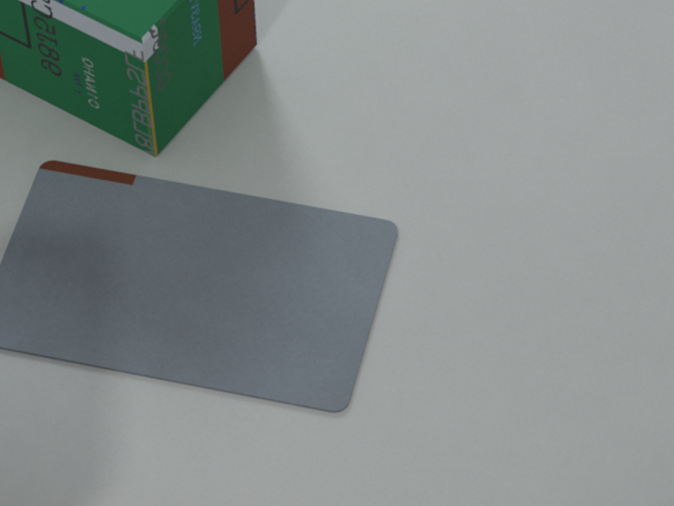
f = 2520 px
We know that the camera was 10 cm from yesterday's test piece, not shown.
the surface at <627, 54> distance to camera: 61 cm
